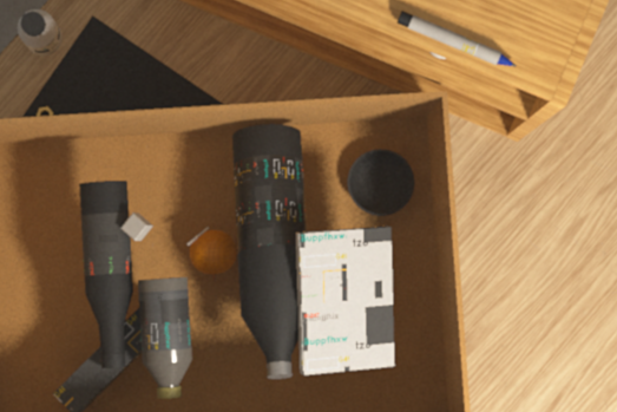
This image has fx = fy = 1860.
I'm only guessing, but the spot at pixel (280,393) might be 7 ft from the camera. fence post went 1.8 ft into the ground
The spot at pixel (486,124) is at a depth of 8 ft.
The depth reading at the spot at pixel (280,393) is 7.9 ft.
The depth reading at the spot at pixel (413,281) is 8 ft.
